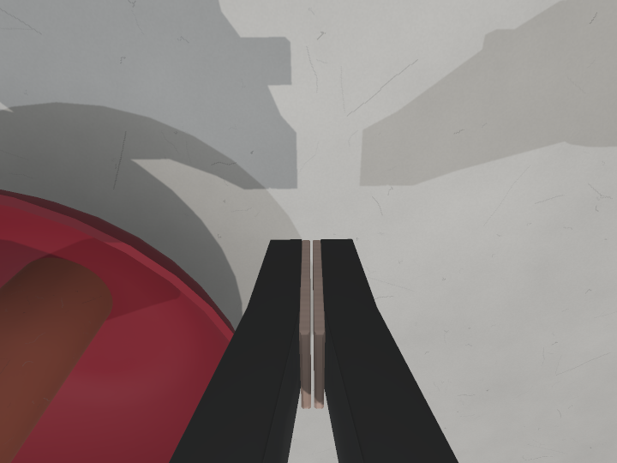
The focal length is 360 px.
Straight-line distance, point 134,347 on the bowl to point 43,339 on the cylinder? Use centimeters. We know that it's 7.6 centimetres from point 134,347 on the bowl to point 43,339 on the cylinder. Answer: 7.6 centimetres
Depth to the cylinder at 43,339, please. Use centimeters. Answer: approximately 16.2 centimetres
